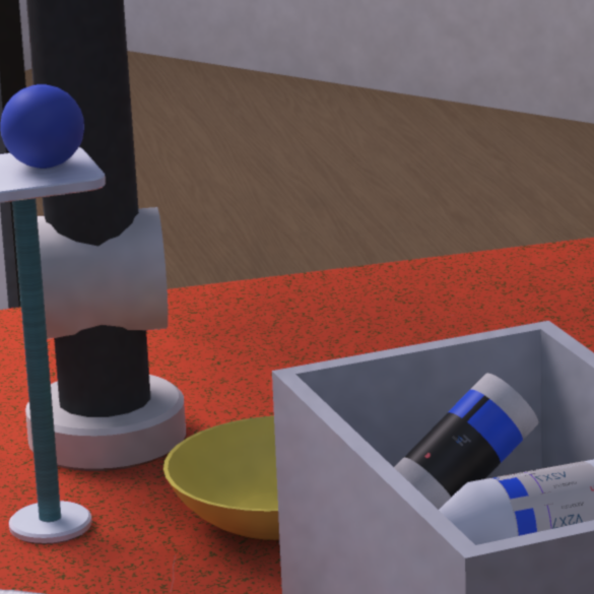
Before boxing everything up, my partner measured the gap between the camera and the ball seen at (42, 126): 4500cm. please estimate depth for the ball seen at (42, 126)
That 4500cm doesn't fit this picture. I'd estimate 167cm.
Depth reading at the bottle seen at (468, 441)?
156cm
